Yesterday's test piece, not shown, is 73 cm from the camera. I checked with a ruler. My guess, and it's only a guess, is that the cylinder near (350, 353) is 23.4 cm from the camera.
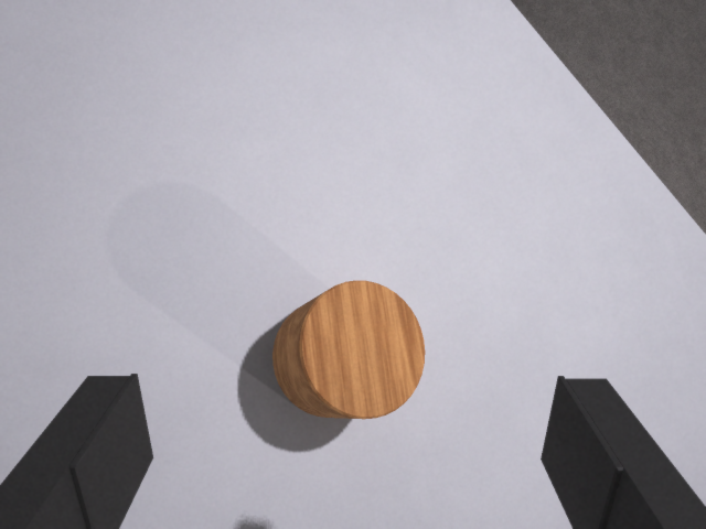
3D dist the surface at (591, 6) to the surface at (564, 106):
180.5 cm
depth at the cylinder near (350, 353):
16.8 cm
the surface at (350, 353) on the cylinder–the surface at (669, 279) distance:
23.3 cm
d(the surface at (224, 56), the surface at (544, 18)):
171.6 cm
